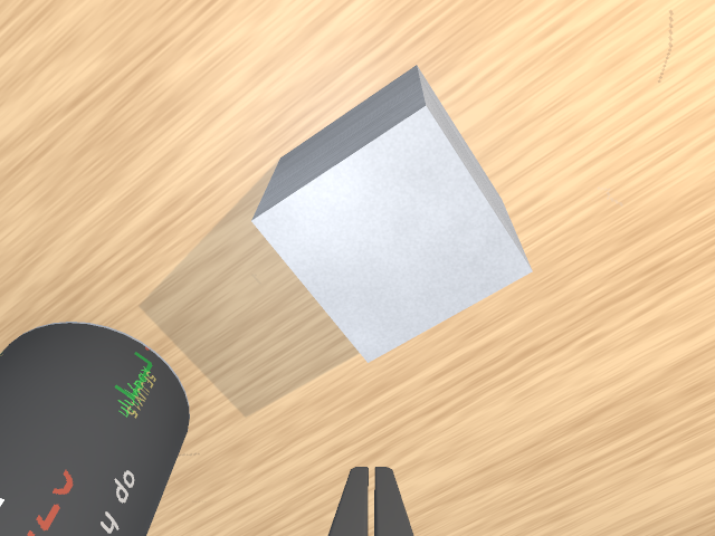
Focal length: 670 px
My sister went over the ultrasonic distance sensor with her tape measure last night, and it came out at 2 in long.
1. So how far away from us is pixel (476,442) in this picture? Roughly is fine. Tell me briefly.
In camera coordinates, pixel (476,442) has a depth of 9 in.
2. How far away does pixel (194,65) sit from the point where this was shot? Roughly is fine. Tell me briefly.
Measured from the camera, pixel (194,65) is 7 in away.
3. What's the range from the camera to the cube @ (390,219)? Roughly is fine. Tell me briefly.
Relative to the camera, the cube @ (390,219) sits at a depth of 6 in.
